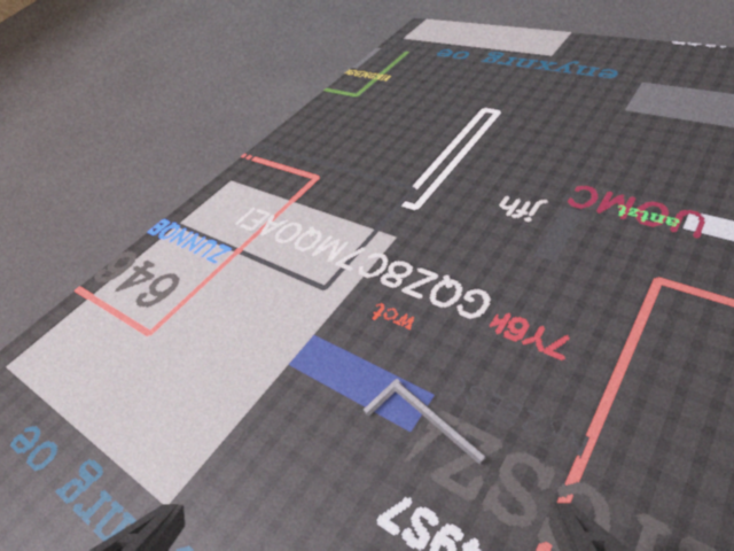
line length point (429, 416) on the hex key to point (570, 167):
137 millimeters
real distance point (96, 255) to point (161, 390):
101 millimeters
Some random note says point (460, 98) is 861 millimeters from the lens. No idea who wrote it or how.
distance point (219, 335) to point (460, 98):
185 millimeters
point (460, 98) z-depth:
285 millimeters
